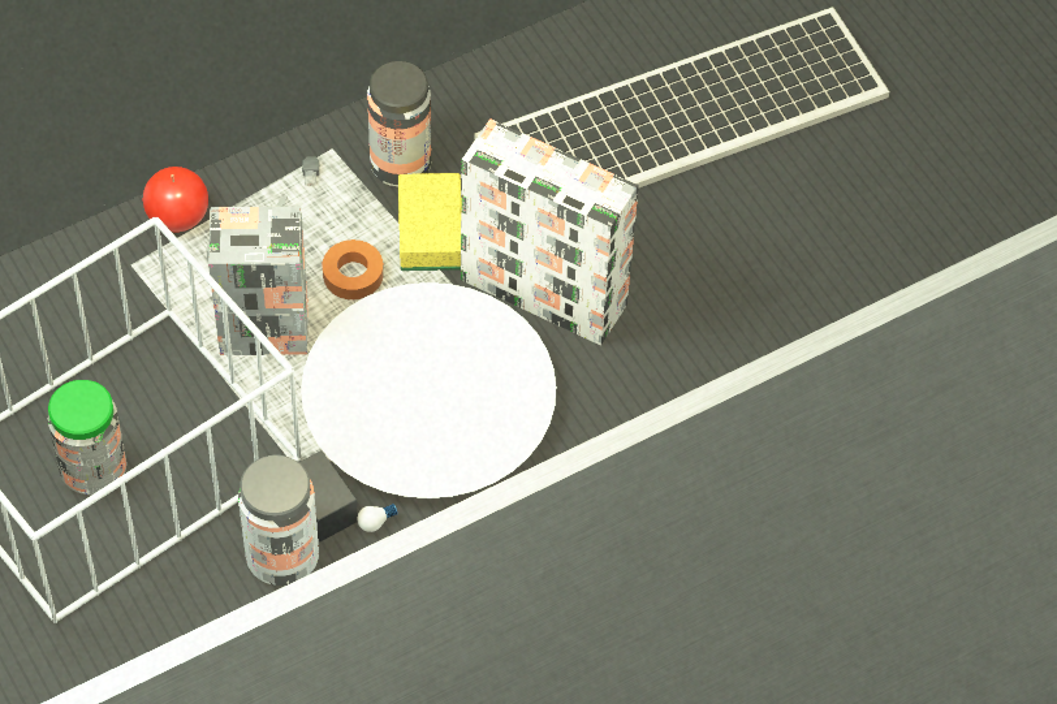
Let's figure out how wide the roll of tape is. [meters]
~0.06 meters

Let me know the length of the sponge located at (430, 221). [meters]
~0.11 meters

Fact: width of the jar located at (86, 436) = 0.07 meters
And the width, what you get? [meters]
0.07 meters

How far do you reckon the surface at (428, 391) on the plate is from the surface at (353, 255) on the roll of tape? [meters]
~0.19 meters

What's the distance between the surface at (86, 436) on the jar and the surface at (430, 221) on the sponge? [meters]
~0.49 meters

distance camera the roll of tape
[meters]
~3.14 meters

